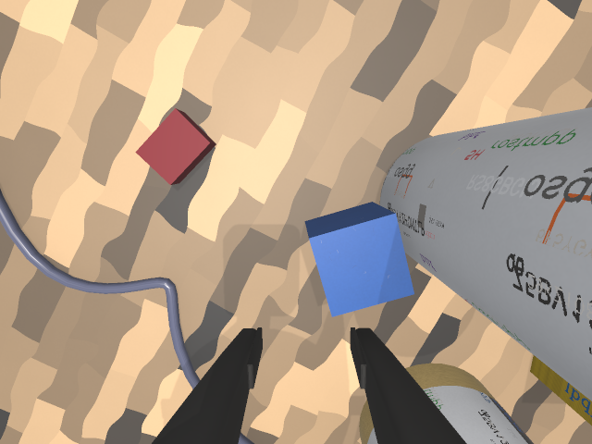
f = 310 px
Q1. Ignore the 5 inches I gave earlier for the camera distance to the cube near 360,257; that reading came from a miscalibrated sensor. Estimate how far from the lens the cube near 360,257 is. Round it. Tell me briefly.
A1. The depth of the cube near 360,257 is 4 inches.

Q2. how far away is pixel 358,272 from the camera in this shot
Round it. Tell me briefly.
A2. Measured from the camera, pixel 358,272 is 4 inches away.

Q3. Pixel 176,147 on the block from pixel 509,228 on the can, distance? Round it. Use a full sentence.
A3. Measured in 3D, the distance from pixel 176,147 on the block to pixel 509,228 on the can is 4 inches.

